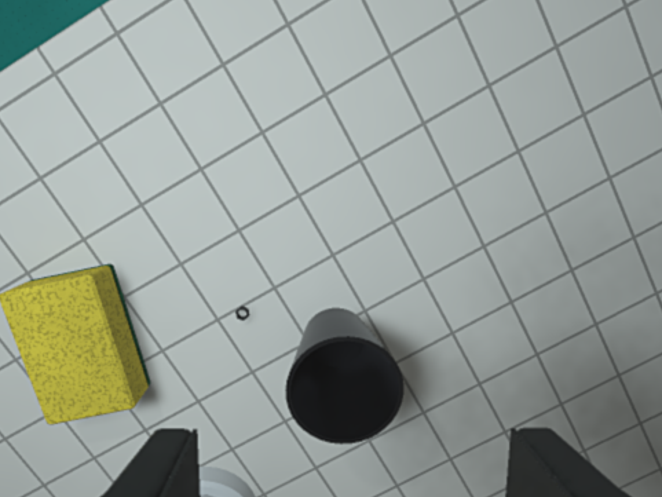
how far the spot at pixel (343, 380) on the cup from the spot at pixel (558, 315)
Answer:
0.179 metres
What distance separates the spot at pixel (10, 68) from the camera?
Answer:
0.298 metres
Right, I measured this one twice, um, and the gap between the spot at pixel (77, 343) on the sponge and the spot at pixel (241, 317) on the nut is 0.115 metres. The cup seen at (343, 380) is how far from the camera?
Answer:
0.335 metres
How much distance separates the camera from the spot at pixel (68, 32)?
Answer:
0.297 metres
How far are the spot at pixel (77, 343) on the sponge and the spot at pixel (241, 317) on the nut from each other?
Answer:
0.115 metres
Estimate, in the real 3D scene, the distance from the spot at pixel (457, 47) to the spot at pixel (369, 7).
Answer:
0.067 metres
